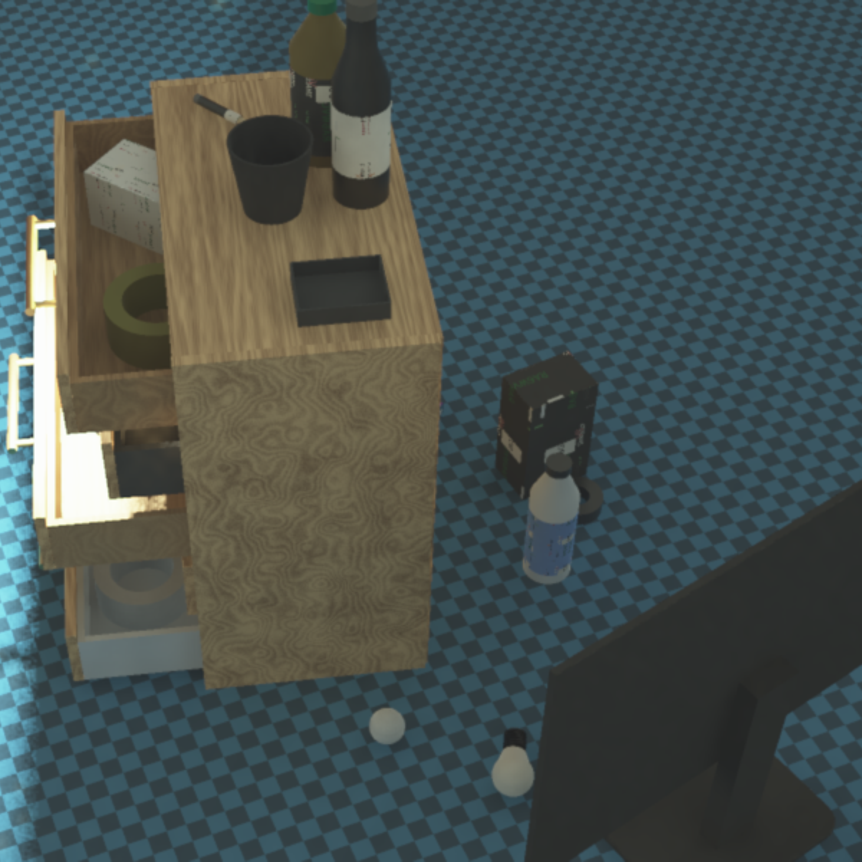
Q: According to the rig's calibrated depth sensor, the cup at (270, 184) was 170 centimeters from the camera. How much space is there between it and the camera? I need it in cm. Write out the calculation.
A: Depth ≈ 170.0 cm (given)
Answer: 170.0 cm
